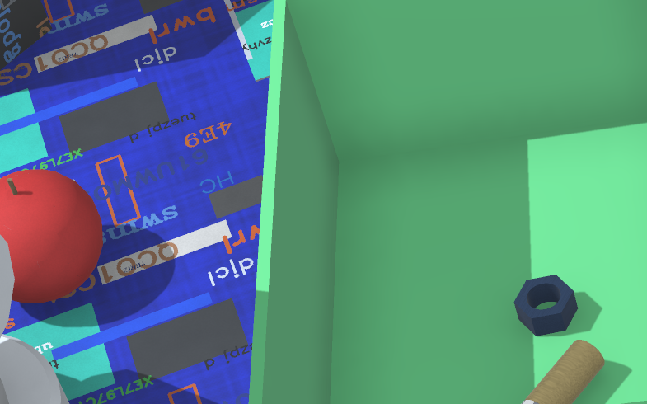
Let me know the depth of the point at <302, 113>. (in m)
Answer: 1.4 m.
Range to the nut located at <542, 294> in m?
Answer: 1.4 m.
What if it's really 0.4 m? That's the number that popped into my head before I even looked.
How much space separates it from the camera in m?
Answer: 1.4 m.
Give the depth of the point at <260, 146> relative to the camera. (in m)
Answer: 1.5 m.
